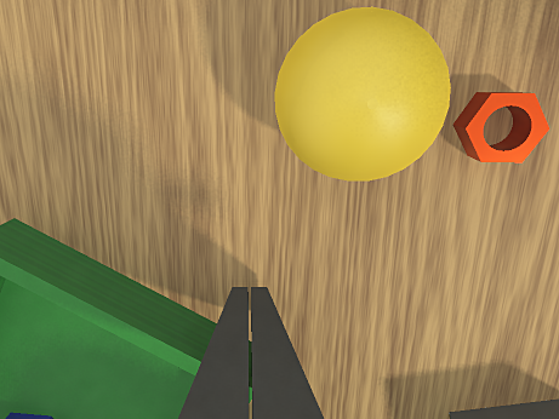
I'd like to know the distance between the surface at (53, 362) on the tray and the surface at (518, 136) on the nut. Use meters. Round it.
About 0.18m apart.
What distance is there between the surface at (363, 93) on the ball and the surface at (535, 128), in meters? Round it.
0.06m or so.
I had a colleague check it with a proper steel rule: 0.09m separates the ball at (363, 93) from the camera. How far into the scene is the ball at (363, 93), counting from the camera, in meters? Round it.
It's 0.09m, as stated.
